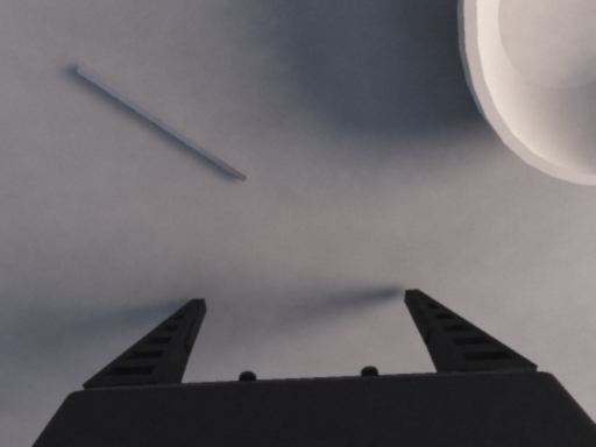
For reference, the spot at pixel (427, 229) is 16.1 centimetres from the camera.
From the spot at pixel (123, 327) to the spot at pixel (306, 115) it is 14.7 centimetres.
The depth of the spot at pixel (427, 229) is 16.1 centimetres.
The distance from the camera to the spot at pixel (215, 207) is 15.2 centimetres.
